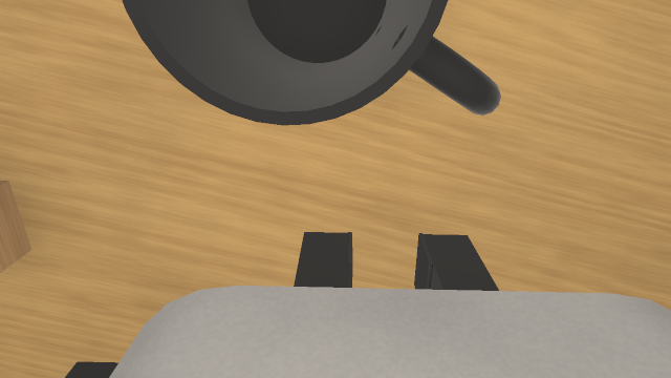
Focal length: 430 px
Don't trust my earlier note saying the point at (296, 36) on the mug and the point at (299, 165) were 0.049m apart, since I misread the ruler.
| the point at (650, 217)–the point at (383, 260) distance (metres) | 0.141 |
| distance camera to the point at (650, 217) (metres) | 0.225 |
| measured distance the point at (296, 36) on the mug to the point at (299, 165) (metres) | 0.062 |
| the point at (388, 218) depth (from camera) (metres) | 0.228 |
